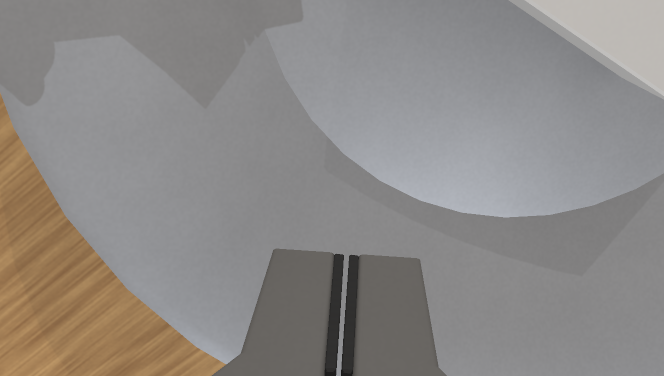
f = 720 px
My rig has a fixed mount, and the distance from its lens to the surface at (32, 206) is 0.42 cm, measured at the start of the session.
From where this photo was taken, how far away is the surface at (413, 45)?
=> Somewhere near 13 cm.
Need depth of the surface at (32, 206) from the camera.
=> 0.42 cm can't be right. It looks like about 13.9 cm.
